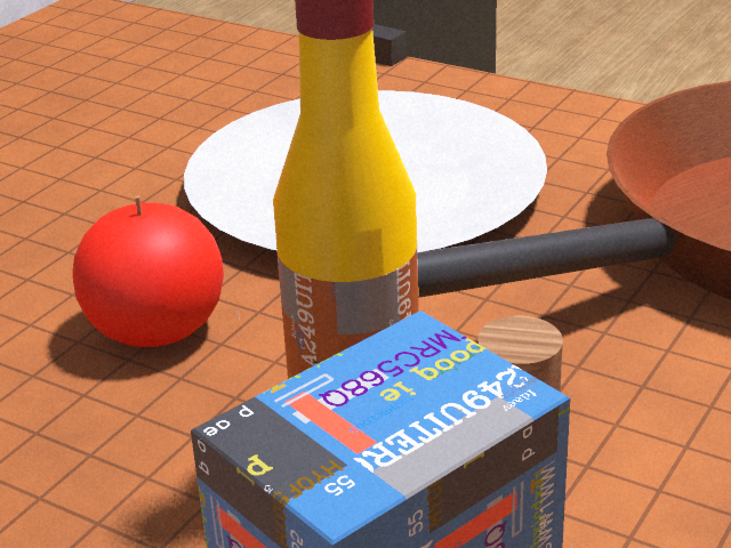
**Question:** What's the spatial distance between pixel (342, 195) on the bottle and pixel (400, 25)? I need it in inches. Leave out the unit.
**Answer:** 68.8

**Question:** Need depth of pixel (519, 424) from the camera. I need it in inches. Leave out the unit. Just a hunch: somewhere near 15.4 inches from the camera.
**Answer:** 15.3

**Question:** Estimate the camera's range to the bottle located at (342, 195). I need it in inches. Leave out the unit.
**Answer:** 20.8

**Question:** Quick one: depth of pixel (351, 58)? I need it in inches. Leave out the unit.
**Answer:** 20.1

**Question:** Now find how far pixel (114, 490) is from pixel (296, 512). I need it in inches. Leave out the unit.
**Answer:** 10.8

